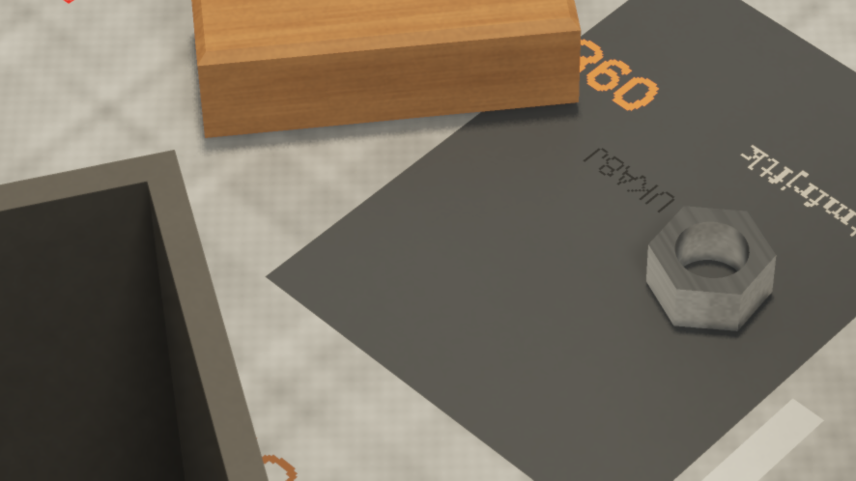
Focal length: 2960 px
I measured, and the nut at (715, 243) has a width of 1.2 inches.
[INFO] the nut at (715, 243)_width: 1.2 inches.
